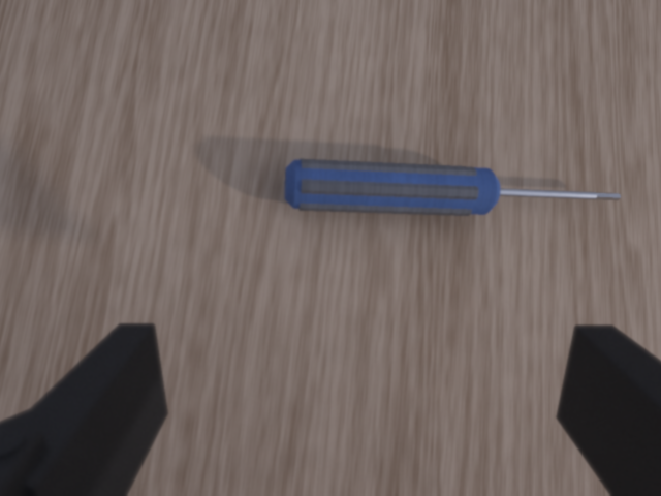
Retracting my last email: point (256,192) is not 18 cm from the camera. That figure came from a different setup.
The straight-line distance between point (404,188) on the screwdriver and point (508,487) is 11 cm.
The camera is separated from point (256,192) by 16 cm.
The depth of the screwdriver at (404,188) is 15 cm.
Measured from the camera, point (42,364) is 14 cm away.
